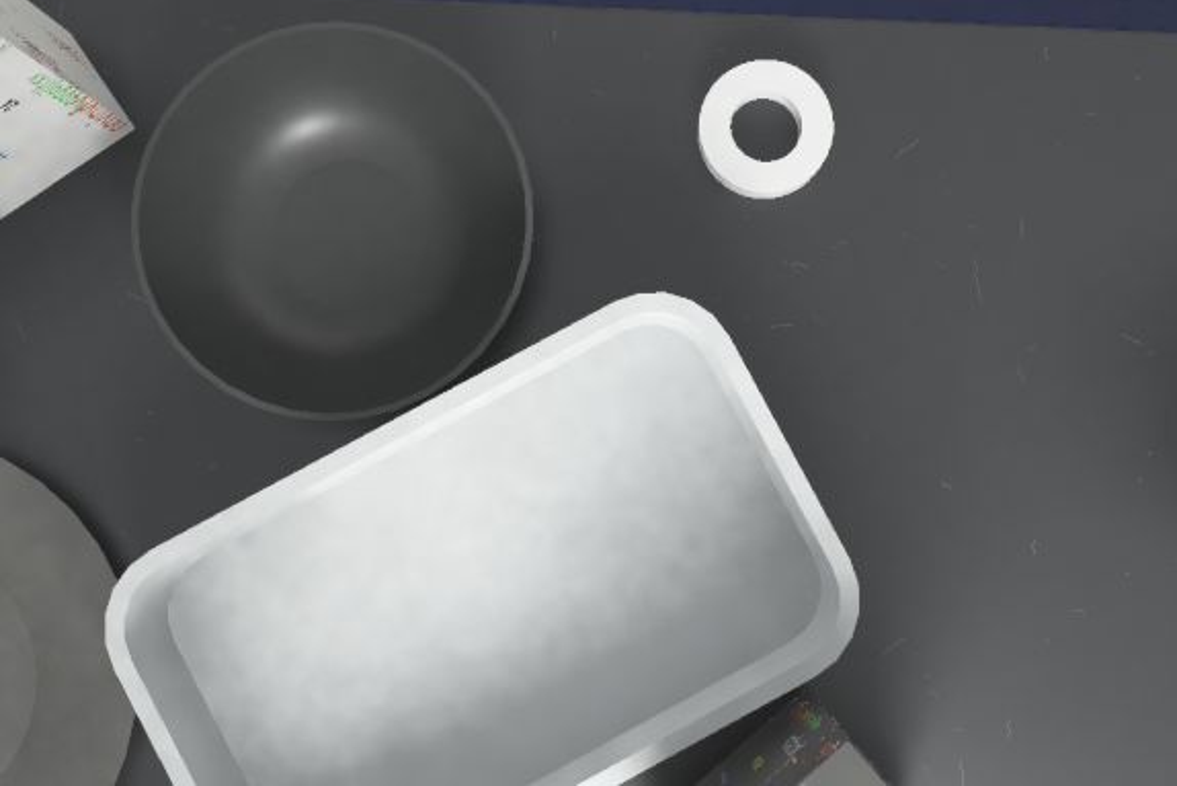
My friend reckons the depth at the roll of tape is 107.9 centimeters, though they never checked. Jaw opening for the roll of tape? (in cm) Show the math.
Distance ≈ 89.8 cm
Edges: (716, 177), (813, 80)
Size in the image = sqrt((813 - 716)^2 + (177 - 80)^2) = 137 px
Focal length ≈ 2020 px
Real size = distance * size in the image / focal length = 89.8 * 137 / 2020 = 6.1 cm
